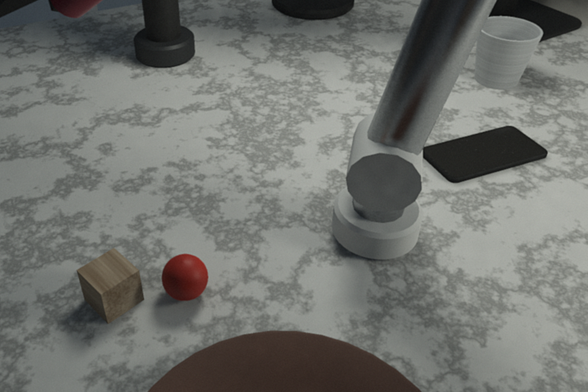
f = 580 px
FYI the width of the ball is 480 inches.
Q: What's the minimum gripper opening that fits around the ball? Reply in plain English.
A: I think there's been a mix-up: it looks like 1.6 inches, not 480 inches.
